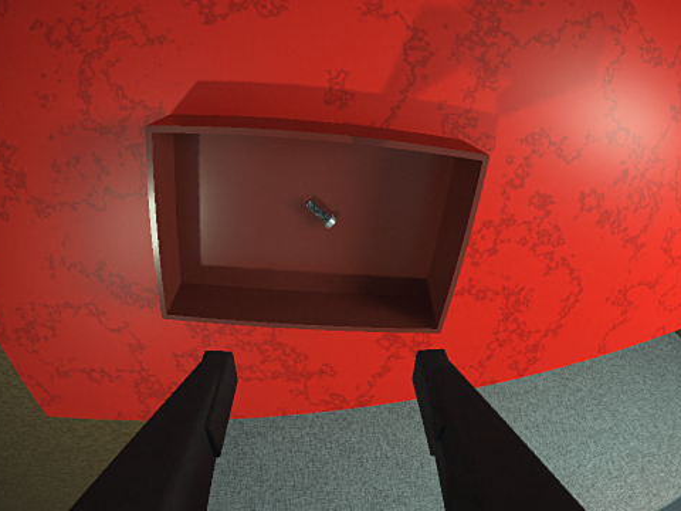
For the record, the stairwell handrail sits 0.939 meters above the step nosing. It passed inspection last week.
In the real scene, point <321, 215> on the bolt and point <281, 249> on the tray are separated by 0.042 meters, point to point.
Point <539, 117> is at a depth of 0.26 meters.
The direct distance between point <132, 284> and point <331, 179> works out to 0.183 meters.
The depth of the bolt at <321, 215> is 0.272 meters.
